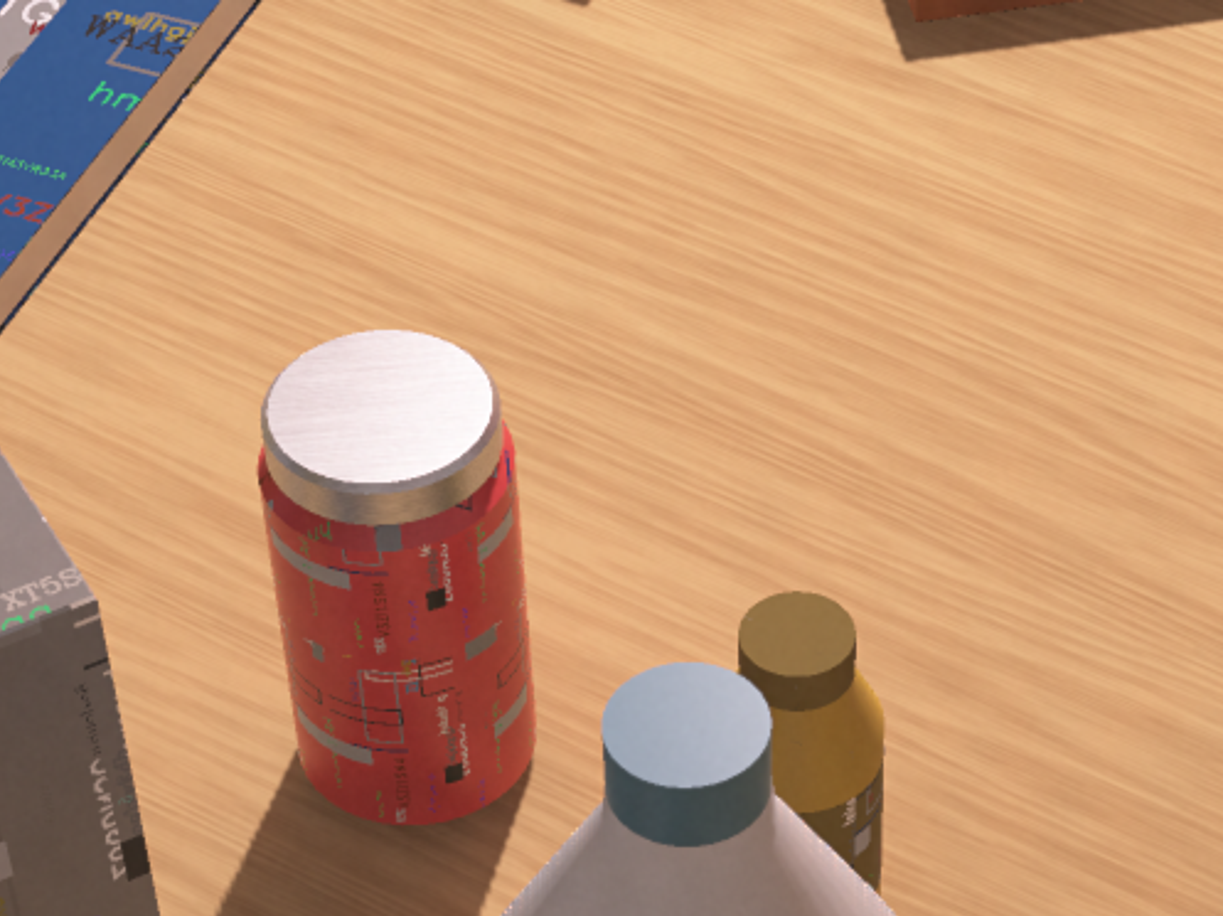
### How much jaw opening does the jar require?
Width-wise, the jar comes in at 0.066 metres.

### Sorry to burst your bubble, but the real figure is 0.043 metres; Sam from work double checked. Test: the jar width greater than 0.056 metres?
No

